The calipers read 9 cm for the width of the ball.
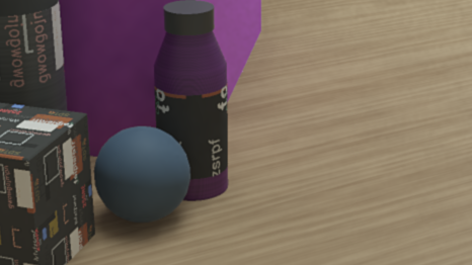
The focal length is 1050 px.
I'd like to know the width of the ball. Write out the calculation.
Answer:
True size = 9.0 cm (given)
So the width is 9.0 cm.
